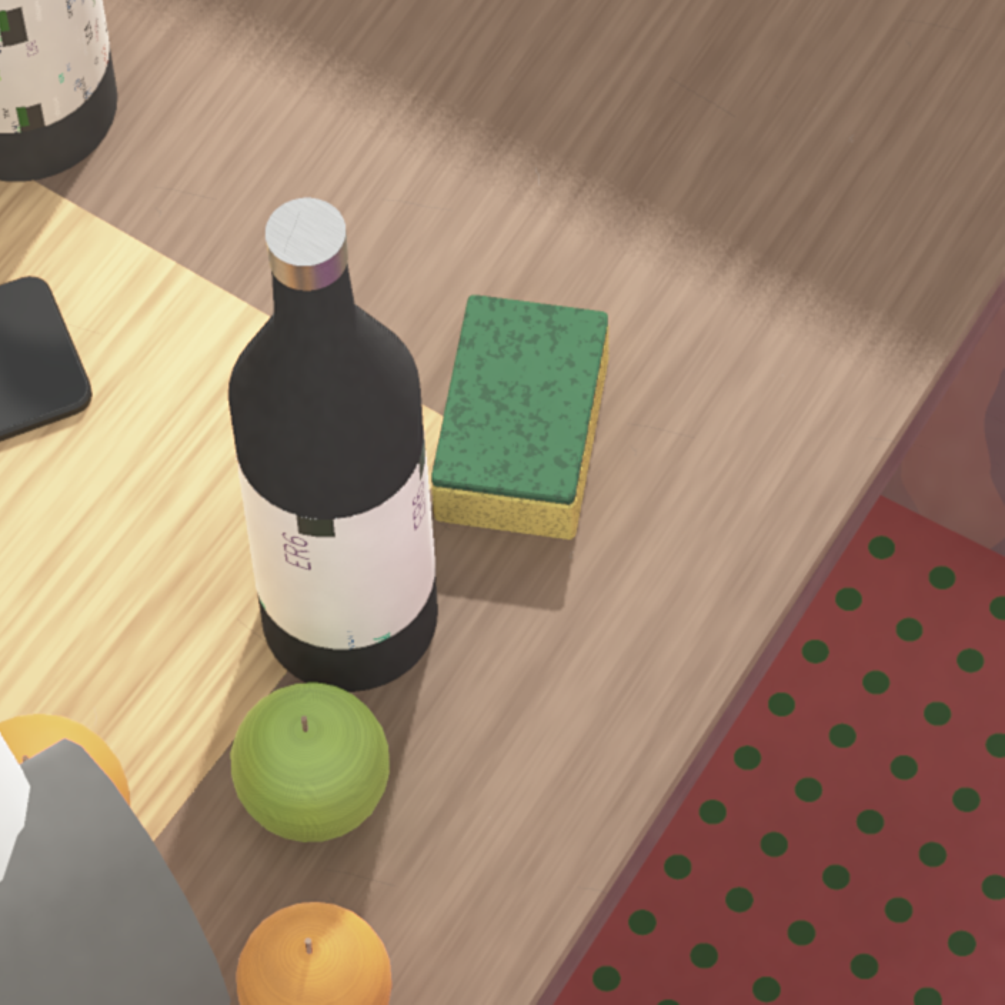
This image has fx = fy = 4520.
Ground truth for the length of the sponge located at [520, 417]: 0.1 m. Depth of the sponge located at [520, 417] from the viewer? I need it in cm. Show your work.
Actual size = 10.0 cm, as given
Endpoints: (498, 529), (541, 303)
Size in the image = √((541 - 498)² + (529 - 303)²) = 230 px
Depth = focal length · actual size / size in the image = 4520 · 10.0 / 230 = 196.5 cm
